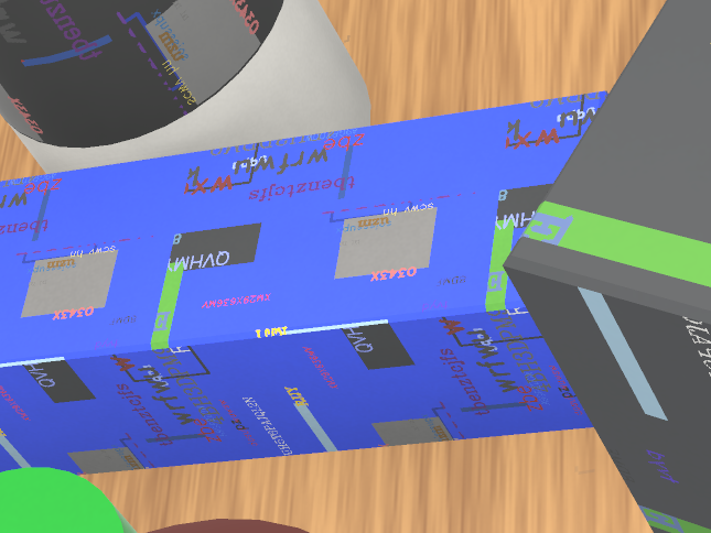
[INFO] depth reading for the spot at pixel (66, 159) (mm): 433
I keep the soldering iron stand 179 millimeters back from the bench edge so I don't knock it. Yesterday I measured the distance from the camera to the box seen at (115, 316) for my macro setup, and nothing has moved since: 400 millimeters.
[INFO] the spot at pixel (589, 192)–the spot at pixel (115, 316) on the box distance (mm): 194
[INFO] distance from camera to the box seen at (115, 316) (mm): 400
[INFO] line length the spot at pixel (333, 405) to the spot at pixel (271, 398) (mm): 10
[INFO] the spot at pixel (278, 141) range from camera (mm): 410
